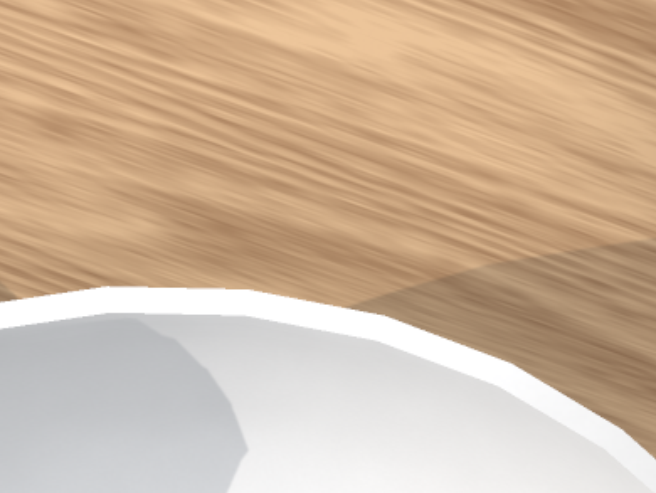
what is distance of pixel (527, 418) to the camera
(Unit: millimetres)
Around 109 mm
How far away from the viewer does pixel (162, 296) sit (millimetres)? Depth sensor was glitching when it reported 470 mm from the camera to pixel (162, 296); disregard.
Around 93 mm
